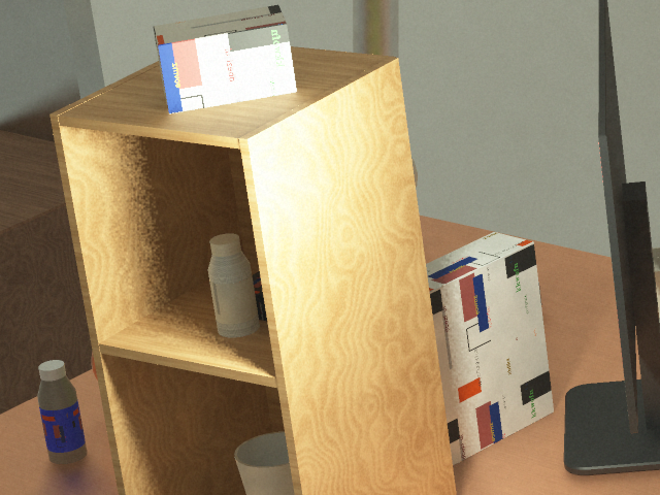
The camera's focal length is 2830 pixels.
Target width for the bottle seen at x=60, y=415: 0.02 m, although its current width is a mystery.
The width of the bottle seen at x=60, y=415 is 0.05 m.
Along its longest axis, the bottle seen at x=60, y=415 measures 0.12 m.
